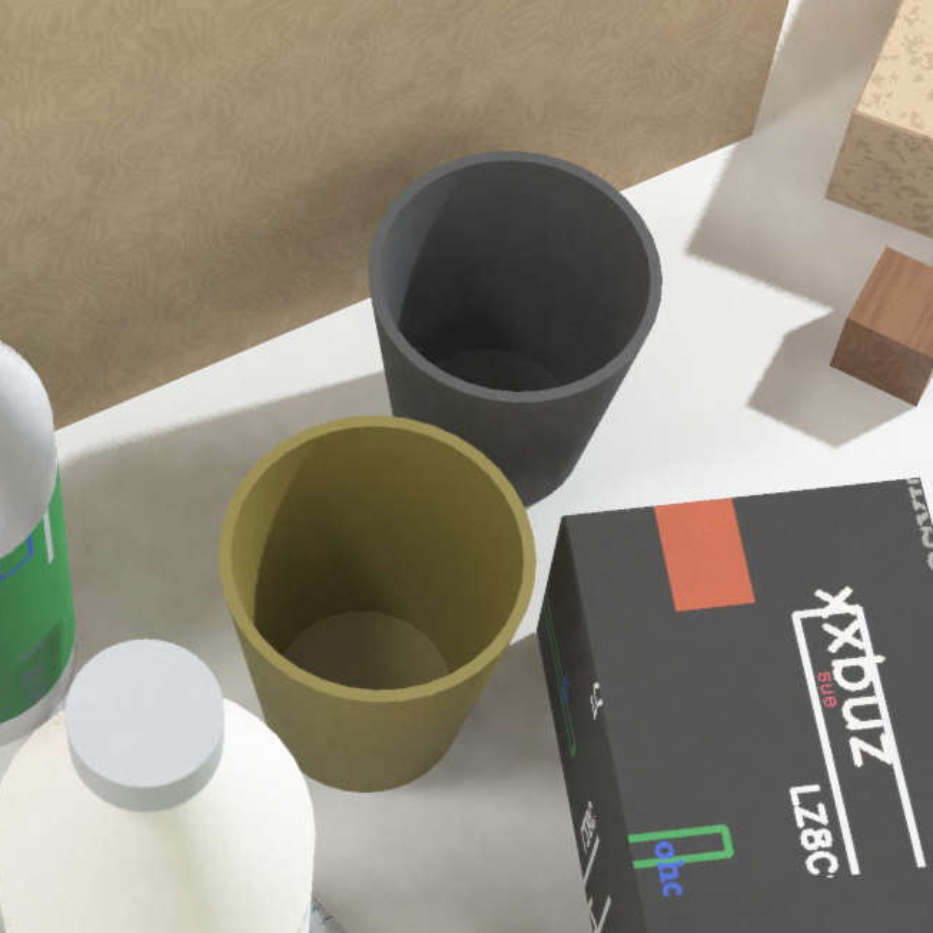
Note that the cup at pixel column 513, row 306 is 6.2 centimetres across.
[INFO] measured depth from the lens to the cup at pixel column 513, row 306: 68.9 centimetres
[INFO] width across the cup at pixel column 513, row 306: 6.2 centimetres
